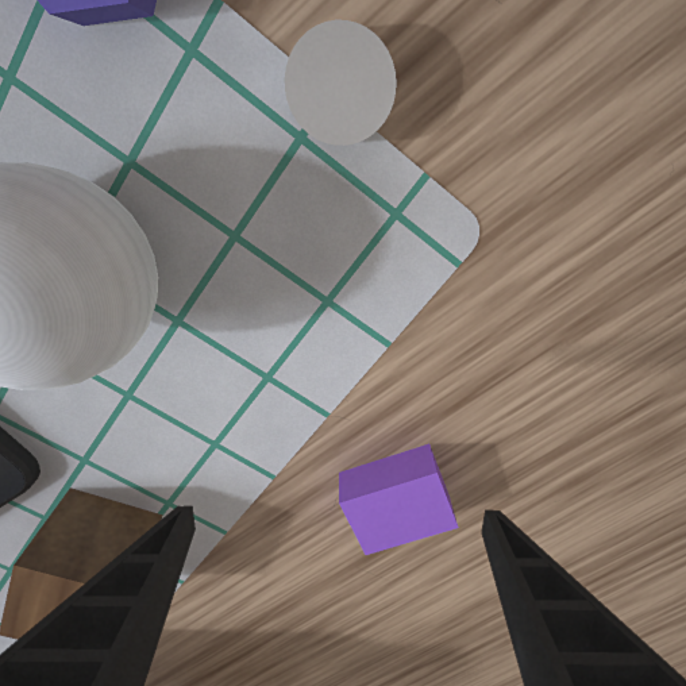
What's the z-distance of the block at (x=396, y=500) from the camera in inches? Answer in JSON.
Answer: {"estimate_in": 6.9}
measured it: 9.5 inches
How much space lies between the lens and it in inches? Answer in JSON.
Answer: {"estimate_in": 9.5}
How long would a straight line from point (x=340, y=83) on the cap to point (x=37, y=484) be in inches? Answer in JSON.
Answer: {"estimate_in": 9.8}
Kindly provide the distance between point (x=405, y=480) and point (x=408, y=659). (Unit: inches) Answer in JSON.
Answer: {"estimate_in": 6.7}
